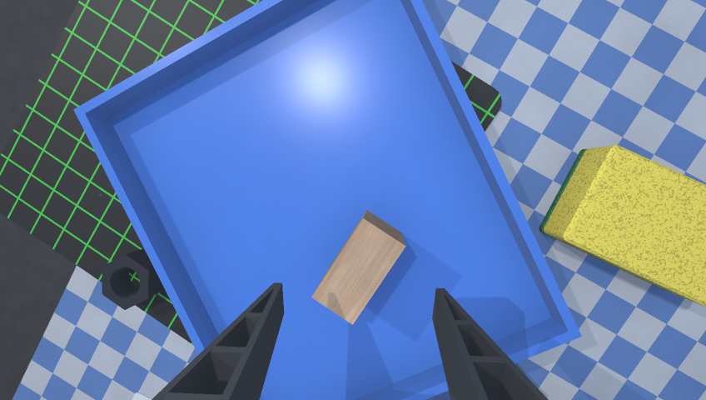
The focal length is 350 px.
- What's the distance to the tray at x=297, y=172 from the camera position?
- Approximately 26.8 centimetres.
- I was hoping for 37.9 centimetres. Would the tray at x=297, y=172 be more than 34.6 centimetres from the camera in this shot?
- No.
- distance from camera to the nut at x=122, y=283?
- Its depth is about 28.1 centimetres.
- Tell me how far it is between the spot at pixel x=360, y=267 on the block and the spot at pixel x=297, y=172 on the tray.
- The distance is about 9.4 centimetres.
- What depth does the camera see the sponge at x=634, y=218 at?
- Maybe 21.7 centimetres.
